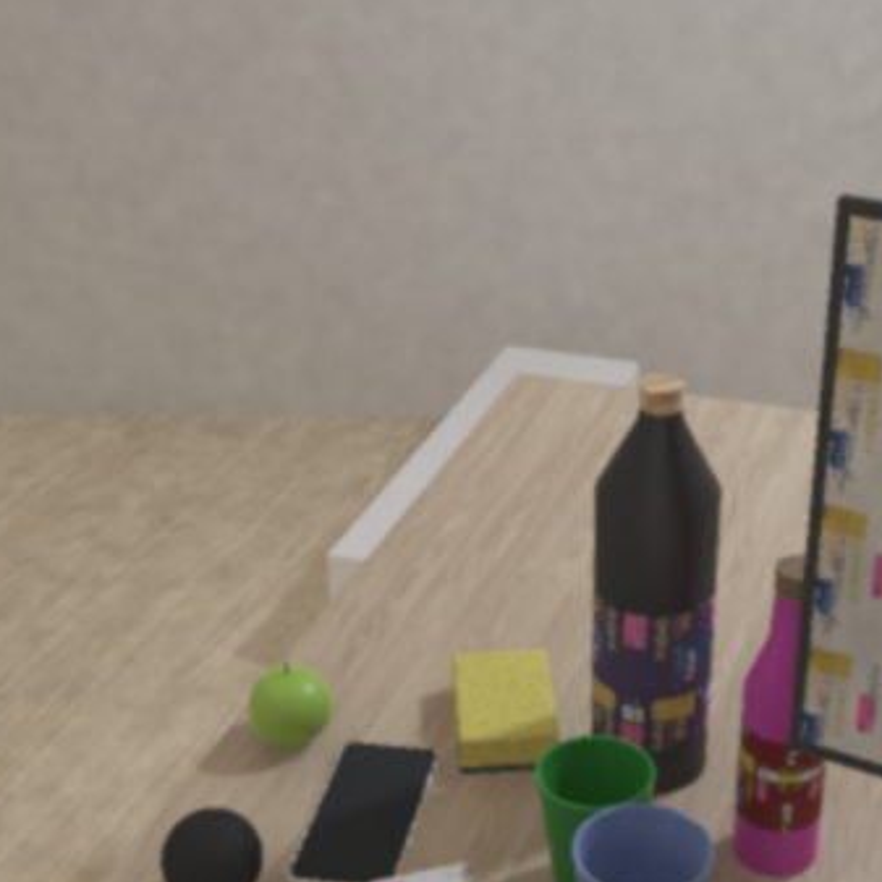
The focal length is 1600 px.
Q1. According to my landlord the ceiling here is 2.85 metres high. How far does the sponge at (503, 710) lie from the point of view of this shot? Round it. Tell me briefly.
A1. In camera coordinates, the sponge at (503, 710) has a depth of 1.21 metres.

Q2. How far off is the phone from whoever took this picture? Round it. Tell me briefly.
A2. The phone is at a depth of 1.13 metres.

